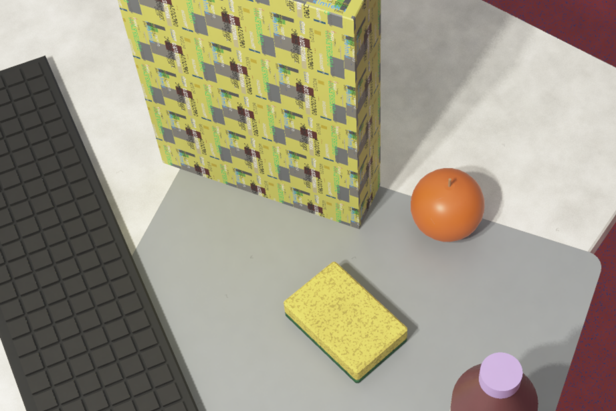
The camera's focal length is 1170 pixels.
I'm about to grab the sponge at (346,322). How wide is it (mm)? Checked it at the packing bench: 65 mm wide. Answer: 65 mm wide.
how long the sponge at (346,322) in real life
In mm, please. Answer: 99 mm end to end.
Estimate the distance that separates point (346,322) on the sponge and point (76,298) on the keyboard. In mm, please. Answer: I get 239 mm.
